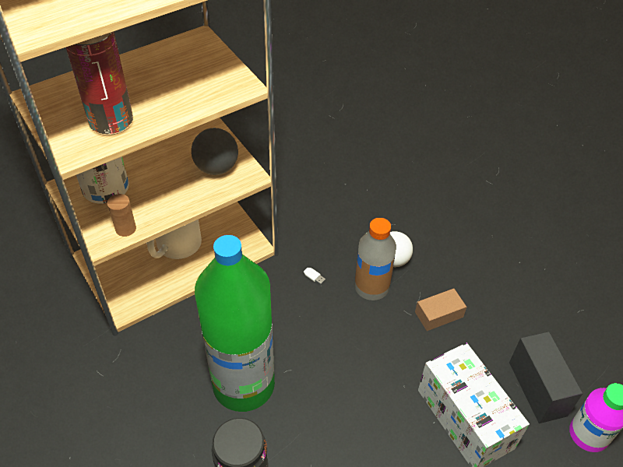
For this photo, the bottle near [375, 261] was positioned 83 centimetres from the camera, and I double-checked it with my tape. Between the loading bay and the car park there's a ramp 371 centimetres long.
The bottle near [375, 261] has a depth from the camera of 83 centimetres.
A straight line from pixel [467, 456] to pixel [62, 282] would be 53 centimetres long.
